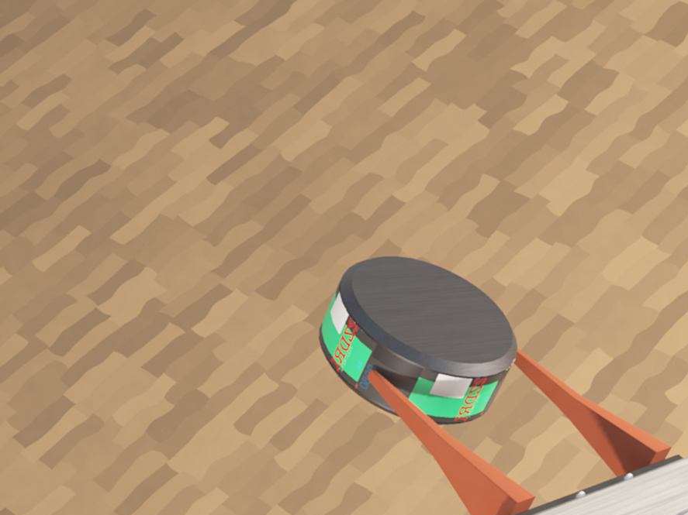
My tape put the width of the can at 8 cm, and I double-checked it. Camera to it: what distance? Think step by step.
True span = 8.0 cm (your figure)
Edges: (332, 298), (502, 383)
Span in the image = √((502 - 332)² + (383 - 298)²) = 190 px
Focal length ≈ 1850 px
Distance = focal length × true span / span in the image = 1850 × 8.0 / 190 = 77.9 cm
